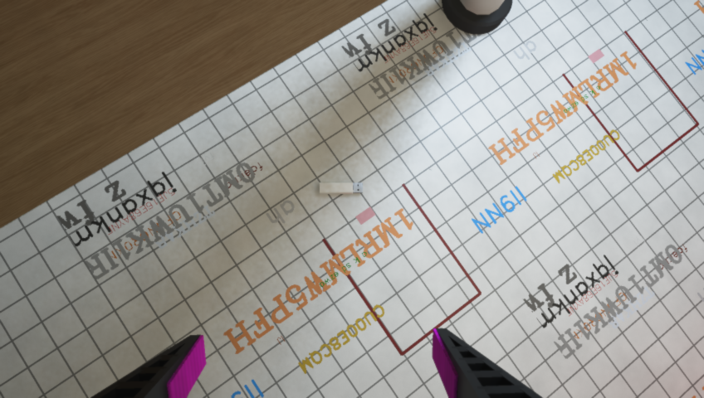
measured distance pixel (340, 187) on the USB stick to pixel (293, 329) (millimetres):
171
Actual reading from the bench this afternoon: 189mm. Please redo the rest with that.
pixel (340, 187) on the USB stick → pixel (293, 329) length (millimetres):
189
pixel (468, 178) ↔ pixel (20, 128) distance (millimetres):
1451
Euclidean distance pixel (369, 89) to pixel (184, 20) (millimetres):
1112
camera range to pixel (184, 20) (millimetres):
1268
